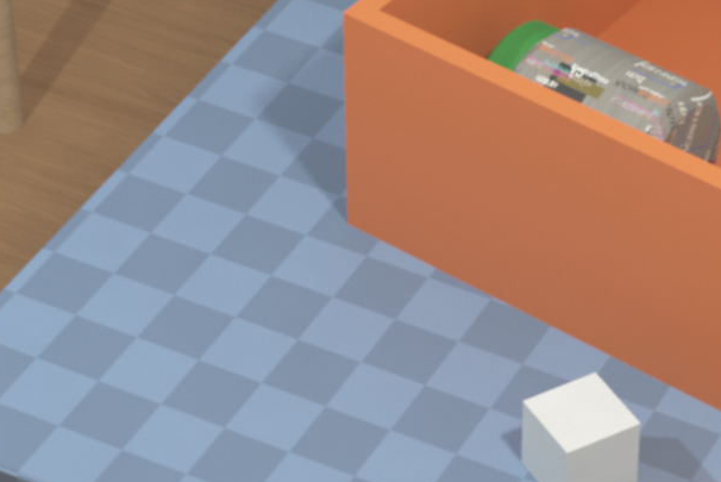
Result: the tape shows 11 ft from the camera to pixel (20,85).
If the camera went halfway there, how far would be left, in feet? That would be 5.5 ft.
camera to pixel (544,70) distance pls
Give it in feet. The camera is 5.8 ft from pixel (544,70).
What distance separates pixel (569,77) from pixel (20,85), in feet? Straight line: 5.4 ft.
